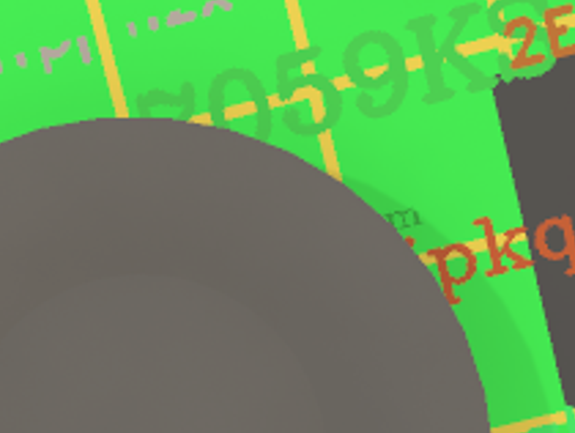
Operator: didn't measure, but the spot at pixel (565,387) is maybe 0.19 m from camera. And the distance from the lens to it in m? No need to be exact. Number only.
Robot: 0.2
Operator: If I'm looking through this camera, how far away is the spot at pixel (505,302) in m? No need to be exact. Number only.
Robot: 0.2
